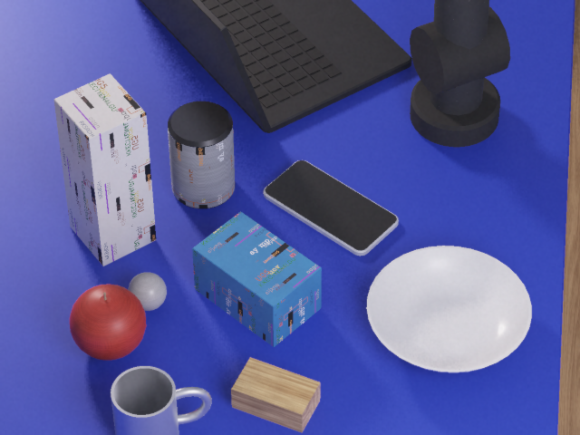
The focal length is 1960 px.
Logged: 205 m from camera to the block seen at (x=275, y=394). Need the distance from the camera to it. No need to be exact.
Roughly 205 centimetres. The 205 m figure must have the wrong number or unit.
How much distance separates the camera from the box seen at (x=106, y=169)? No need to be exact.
211 centimetres
